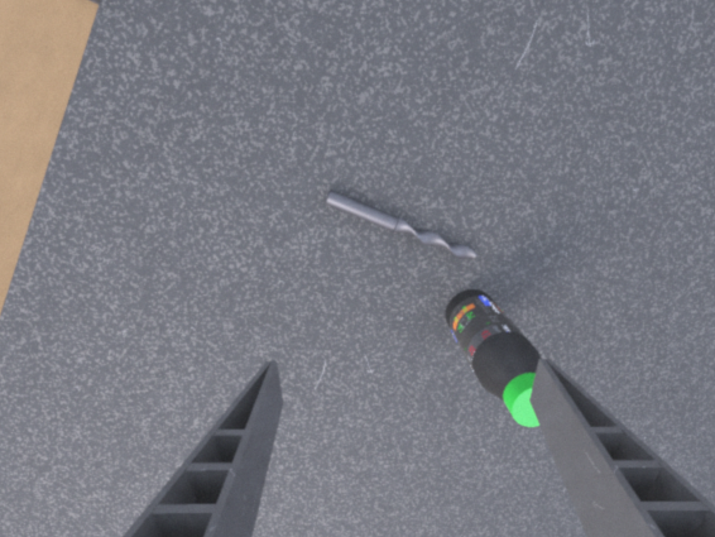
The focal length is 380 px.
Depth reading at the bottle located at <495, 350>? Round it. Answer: 10 inches.
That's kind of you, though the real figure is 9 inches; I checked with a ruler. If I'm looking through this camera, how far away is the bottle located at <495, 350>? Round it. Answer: 9 inches.
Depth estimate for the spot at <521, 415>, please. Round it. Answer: 8 inches.
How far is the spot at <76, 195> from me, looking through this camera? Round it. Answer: 10 inches.
